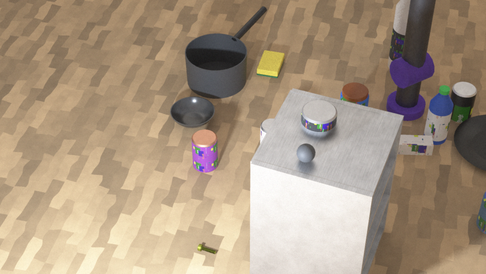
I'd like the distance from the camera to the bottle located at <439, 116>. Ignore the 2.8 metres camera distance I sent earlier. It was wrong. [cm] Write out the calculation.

True span ≈ 6.7 cm
Edge pixels: (428, 112), (450, 117)
Apparent span = √((450 - 428)² + (117 - 112)²) = 23 px
Focal length ≈ 850 px
Depth = focal length · true span / apparent span = 850 · 6.7 / 23 = 247.6 cm
